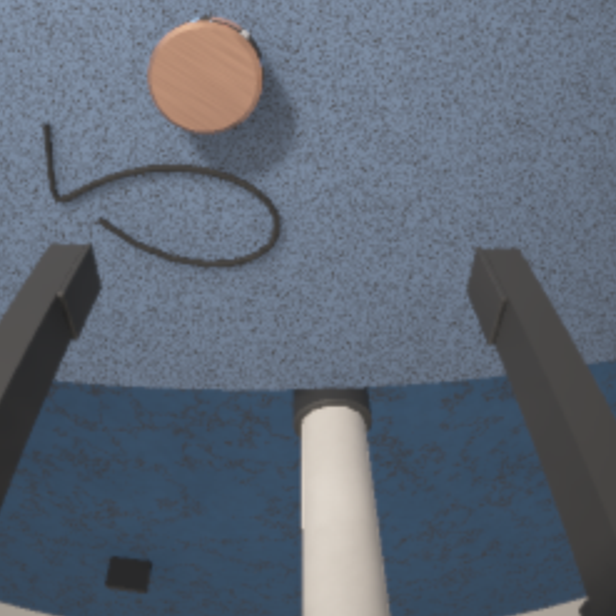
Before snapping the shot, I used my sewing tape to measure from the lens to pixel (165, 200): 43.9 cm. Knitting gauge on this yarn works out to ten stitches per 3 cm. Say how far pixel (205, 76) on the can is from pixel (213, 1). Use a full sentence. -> A string stretched from pixel (205, 76) on the can to pixel (213, 1) would measure 6.1 cm.
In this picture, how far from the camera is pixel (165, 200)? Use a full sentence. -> Seen from the camera, pixel (165, 200) lies at a depth of 43.9 cm.
